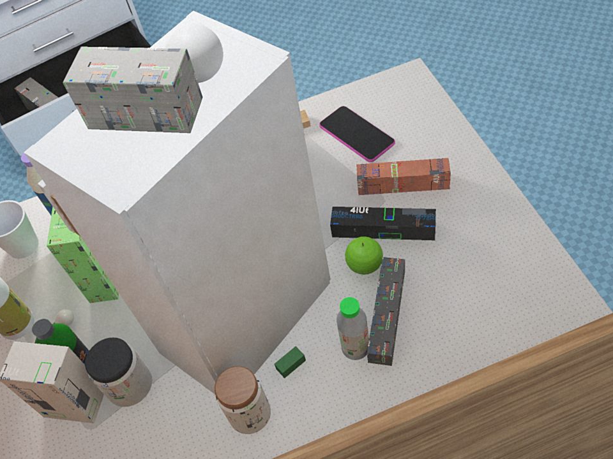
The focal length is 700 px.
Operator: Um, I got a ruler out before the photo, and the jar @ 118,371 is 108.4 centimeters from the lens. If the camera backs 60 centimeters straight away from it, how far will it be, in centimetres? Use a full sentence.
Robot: That comes to 168.4 centimeters.
